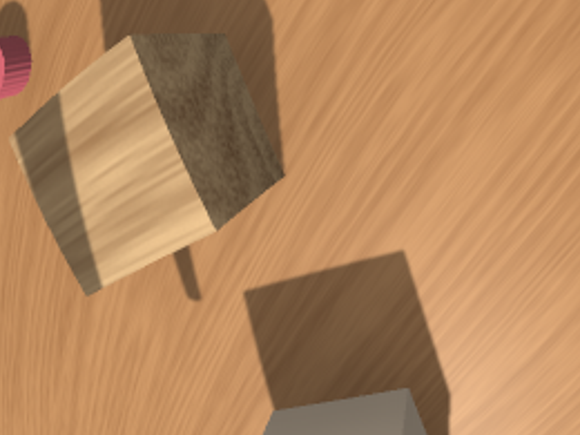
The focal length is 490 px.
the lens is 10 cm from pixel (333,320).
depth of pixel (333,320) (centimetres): 10
